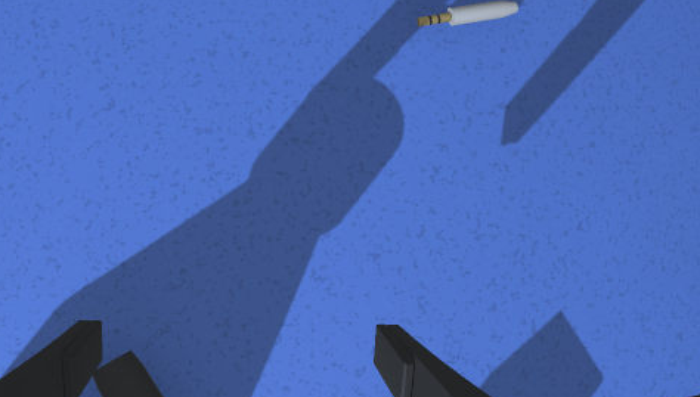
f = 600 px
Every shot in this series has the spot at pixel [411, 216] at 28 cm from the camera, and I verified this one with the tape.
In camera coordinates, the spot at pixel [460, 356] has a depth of 27 cm.
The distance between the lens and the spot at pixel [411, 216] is 28 cm.
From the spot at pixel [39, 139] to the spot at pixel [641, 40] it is 34 cm.
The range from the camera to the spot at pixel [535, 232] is 29 cm.
